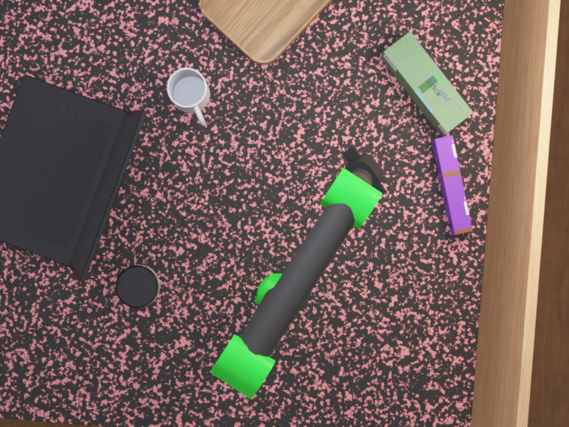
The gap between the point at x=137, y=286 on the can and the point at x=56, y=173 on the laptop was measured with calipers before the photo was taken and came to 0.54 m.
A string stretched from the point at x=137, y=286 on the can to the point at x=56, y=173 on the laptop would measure 0.54 m.
